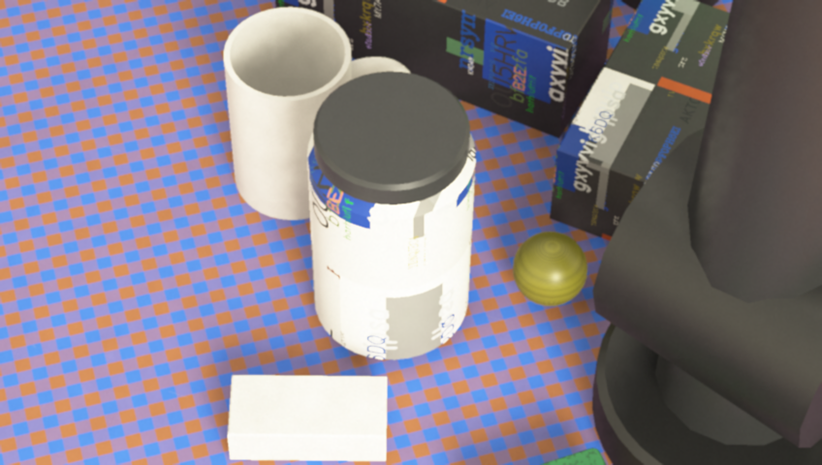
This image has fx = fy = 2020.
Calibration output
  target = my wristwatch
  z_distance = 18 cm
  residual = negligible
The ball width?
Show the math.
Distance from the camera ≈ 106.1 cm
Endpoints: (513, 268), (586, 268)
Span in pixels = 586 - 513 = 73 px
Actual span = distance from the camera · span in pixels / focal length = 106.1 · 73 / 2020 = 3.8 cm
